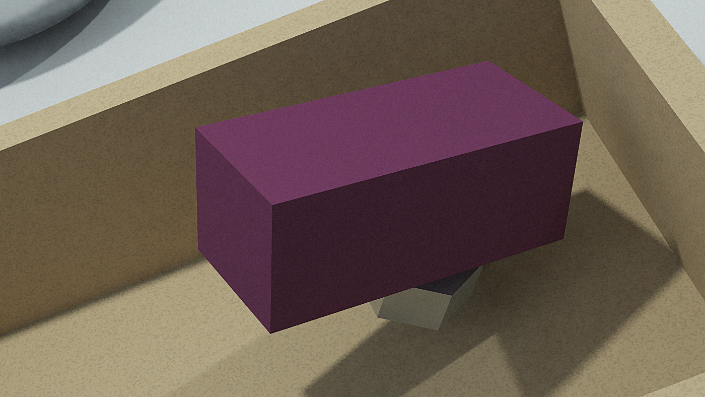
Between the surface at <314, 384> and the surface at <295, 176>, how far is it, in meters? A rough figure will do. Roughly 0.09 m in a straight line.
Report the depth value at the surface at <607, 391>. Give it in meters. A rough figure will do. Maybe 0.34 m.
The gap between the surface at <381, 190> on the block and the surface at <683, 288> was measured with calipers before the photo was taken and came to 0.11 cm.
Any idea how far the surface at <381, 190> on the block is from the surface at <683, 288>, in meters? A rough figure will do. About 0.11 m, going by the photo. Is 0.11 cm a typo?
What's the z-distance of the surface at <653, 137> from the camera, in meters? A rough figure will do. Approximately 0.34 m.
